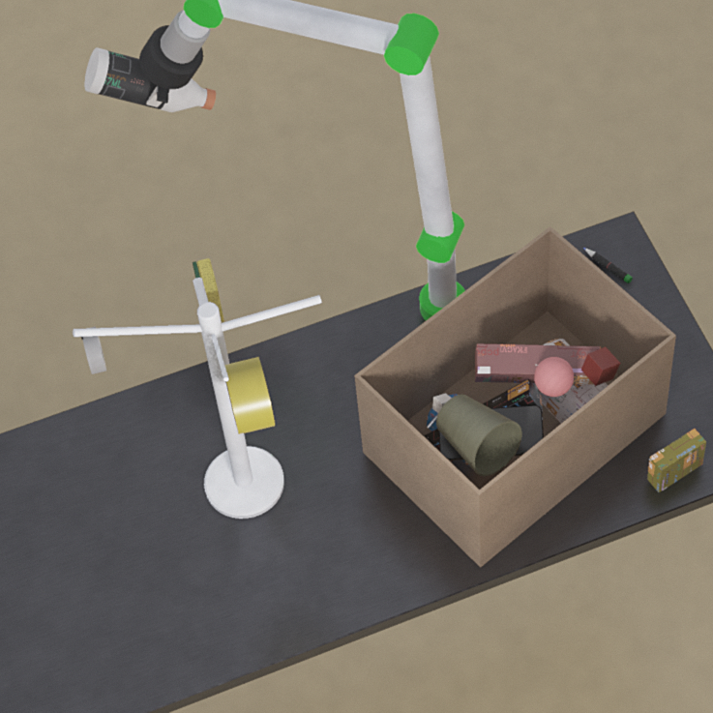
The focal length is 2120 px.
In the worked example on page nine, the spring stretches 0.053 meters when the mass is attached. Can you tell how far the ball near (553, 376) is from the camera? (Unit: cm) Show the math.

Physical size ~ 5.5 cm
Endpoints: (534, 376), (573, 376)
Size in the image = 573 - 534 = 39 px
Distance = focal length * physical size / size in the image = 2120 * 5.5 / 39 = 299.0 cm
